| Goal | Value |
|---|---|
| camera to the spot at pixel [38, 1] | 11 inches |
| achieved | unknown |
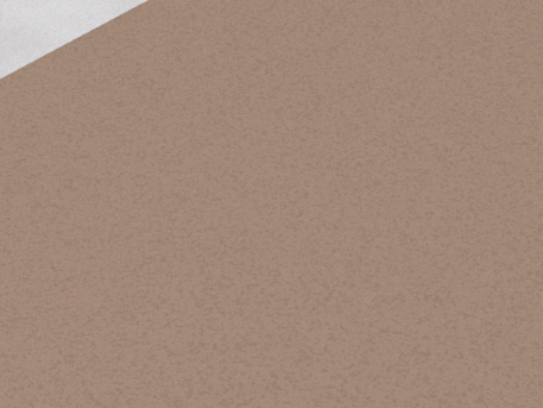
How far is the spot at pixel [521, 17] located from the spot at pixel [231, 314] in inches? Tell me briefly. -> Around 4.9 inches.
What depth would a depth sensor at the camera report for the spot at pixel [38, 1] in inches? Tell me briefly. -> Close to 19.2 inches.
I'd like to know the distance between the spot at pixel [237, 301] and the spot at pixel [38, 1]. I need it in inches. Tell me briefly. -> Somewhere around 6.6 inches.
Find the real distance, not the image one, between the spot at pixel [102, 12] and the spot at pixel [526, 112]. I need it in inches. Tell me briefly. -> I'd say 5.2 inches.
